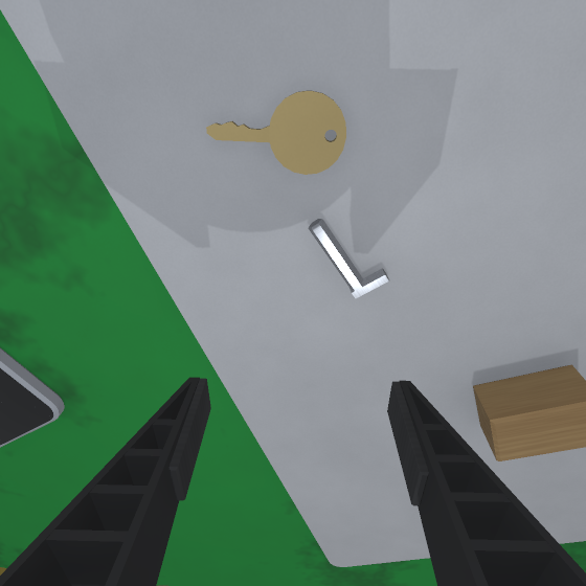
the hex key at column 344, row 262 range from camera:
14.7 cm
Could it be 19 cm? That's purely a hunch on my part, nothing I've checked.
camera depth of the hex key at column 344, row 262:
14.7 cm
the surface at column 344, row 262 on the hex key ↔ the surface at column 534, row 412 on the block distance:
10.5 cm
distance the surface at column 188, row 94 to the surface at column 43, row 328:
13.4 cm
